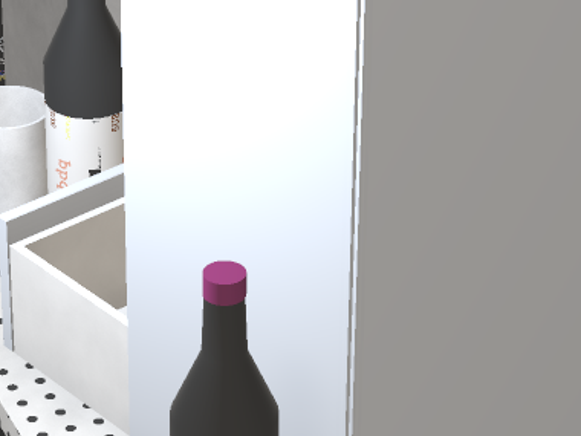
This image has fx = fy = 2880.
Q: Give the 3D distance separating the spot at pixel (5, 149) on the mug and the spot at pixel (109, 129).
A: 0.14 m.
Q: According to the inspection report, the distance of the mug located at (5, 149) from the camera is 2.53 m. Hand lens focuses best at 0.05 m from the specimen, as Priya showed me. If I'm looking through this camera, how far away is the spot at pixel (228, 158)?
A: 2.02 m.
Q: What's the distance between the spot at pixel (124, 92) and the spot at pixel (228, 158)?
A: 0.12 m.
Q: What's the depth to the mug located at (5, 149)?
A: 2.53 m.
